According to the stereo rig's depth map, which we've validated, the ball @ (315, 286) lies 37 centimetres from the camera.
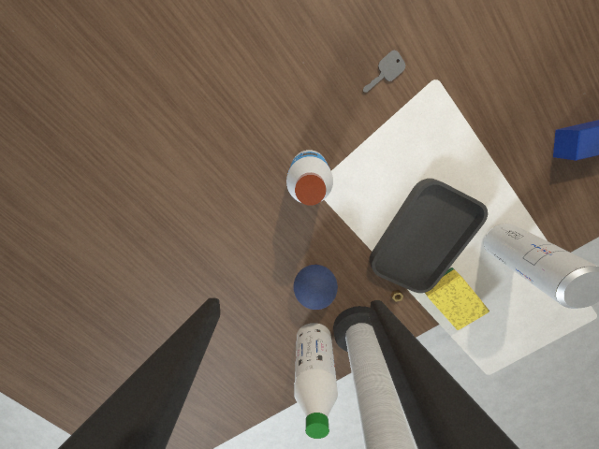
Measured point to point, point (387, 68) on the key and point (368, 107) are 5 centimetres apart.
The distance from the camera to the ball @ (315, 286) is 37 centimetres.
